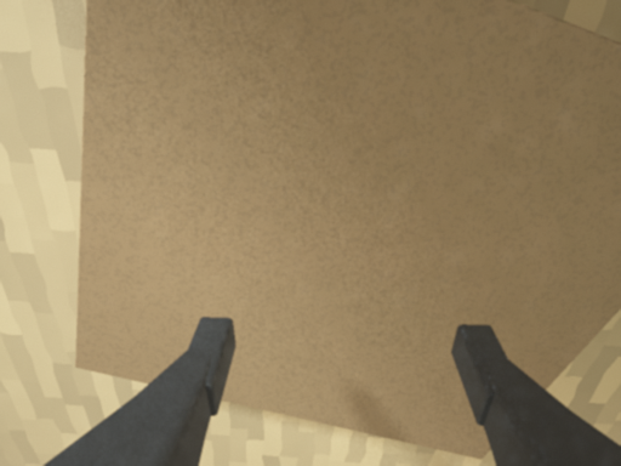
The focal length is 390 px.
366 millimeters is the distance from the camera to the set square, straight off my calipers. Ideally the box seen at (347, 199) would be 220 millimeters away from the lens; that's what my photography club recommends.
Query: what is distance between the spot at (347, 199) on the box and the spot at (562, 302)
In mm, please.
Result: I get 114 millimeters.
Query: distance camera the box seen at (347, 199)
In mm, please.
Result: Somewhere near 159 millimeters.
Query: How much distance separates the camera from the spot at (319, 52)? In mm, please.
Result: It's roughly 133 millimeters from the lens.
